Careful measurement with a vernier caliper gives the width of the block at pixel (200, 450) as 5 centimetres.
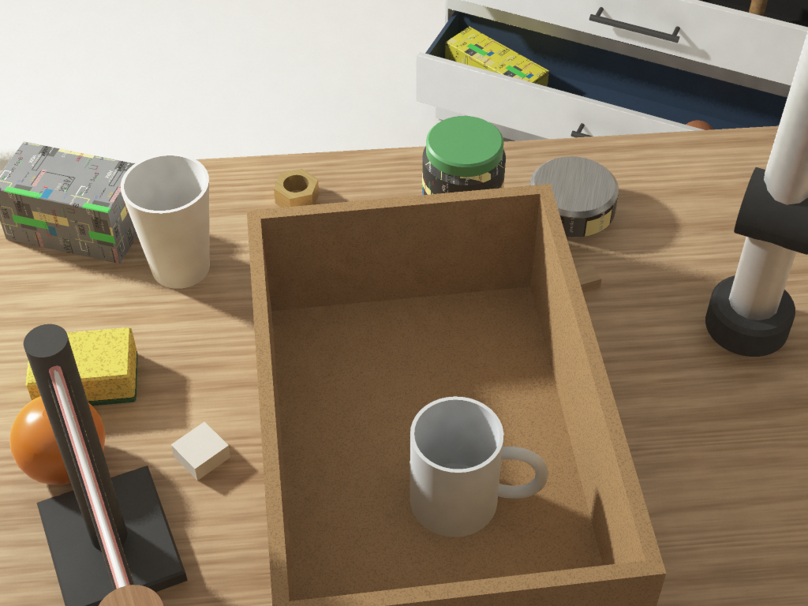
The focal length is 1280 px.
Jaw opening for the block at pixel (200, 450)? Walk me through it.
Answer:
True size ~ 5.0 cm, as given
No estimate is needed, so the answer is 5.0 cm.
